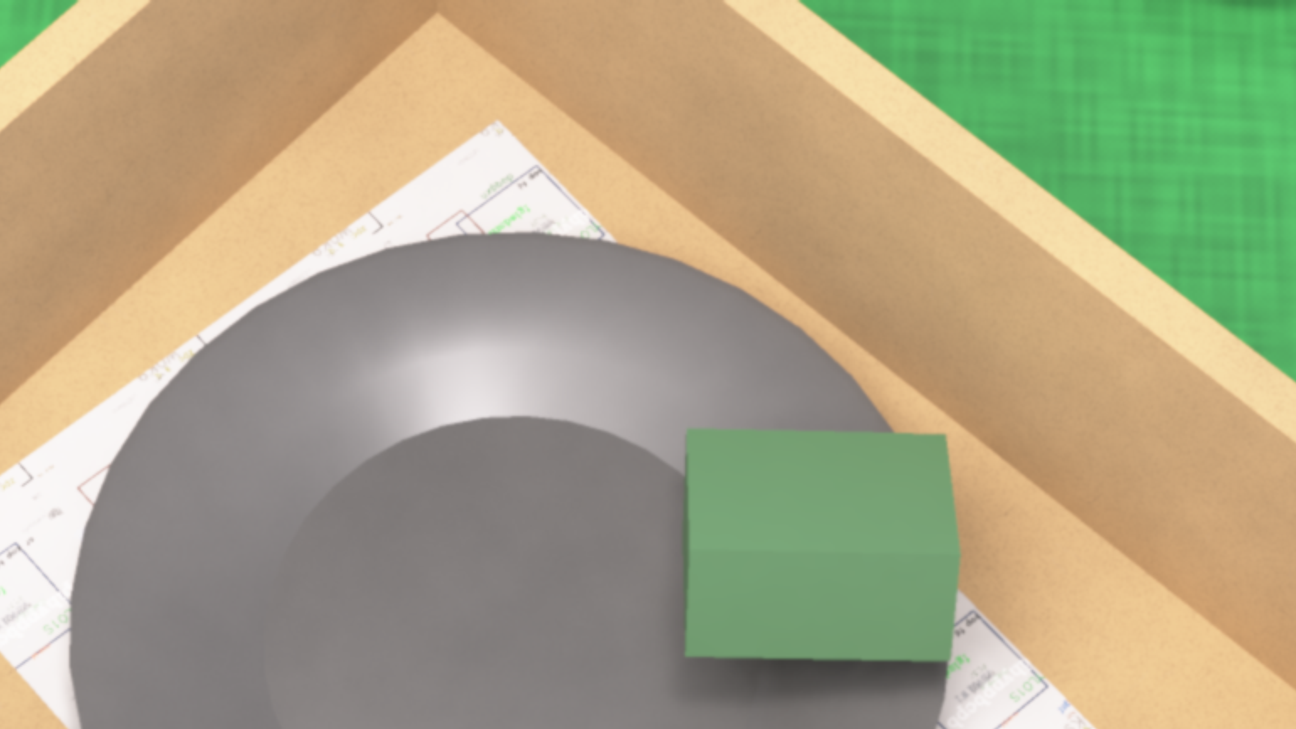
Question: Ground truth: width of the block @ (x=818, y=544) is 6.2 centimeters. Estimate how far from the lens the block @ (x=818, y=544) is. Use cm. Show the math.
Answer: Actual size = 6.2 cm, as given
Edges: (683, 542), (958, 548)
Size in pixels = sqrt((958 - 683)^2 + (548 - 542)^2) = 275 px
Focal length ≈ 3870 px
Depth = focal length * actual size / size in pixels = 3870 * 6.2 / 275 = 87.3 cm
